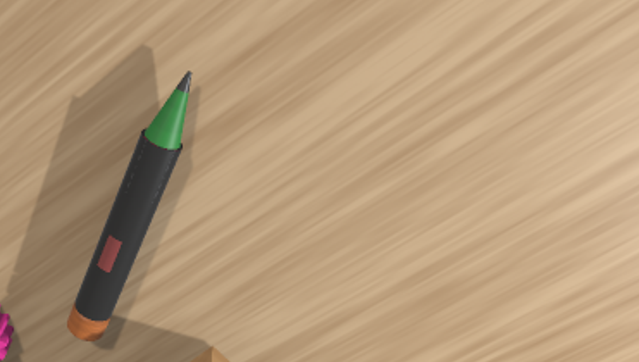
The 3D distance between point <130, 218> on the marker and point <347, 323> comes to 73 millimeters.
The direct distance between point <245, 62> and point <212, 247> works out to 55 millimeters.
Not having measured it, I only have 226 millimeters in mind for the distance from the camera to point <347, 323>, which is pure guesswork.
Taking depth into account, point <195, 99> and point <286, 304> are 68 millimeters apart.
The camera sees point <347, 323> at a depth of 216 millimeters.
